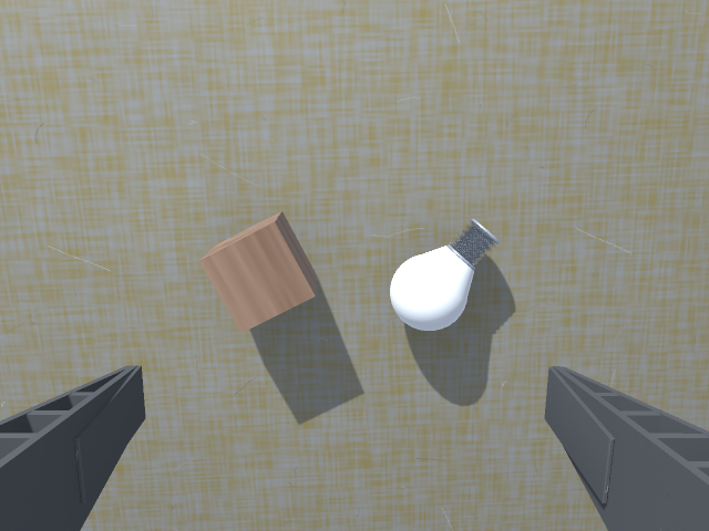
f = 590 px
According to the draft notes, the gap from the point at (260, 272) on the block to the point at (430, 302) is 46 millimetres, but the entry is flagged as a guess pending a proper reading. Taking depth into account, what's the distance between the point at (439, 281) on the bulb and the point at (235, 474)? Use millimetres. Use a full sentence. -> As the crow flies, the point at (439, 281) on the bulb to the point at (235, 474) is 150 millimetres.
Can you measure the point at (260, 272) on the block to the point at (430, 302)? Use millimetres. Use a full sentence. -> Measured point to point, the point at (260, 272) on the block and the point at (430, 302) are 73 millimetres apart.
